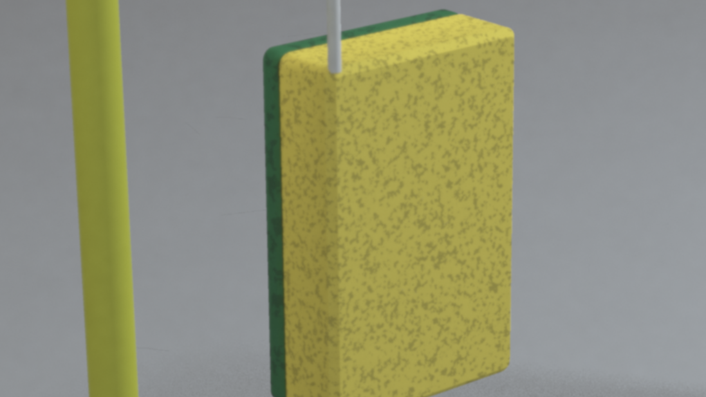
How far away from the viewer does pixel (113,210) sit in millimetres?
541 millimetres
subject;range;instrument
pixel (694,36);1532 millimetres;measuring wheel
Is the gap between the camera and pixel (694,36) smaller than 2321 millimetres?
Yes
